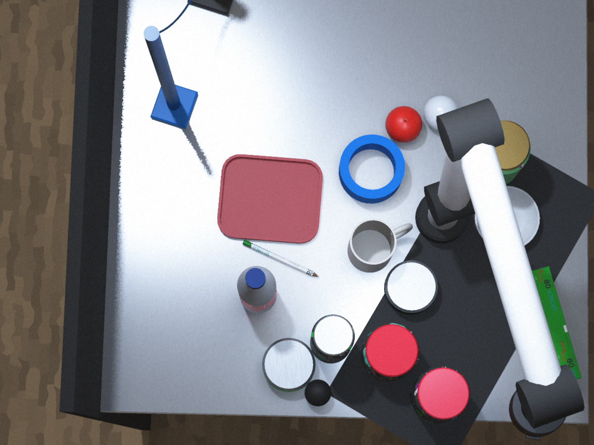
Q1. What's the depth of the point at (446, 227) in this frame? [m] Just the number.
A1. 2.45

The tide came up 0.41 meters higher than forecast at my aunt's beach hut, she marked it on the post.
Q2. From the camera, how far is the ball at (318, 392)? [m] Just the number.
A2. 2.42

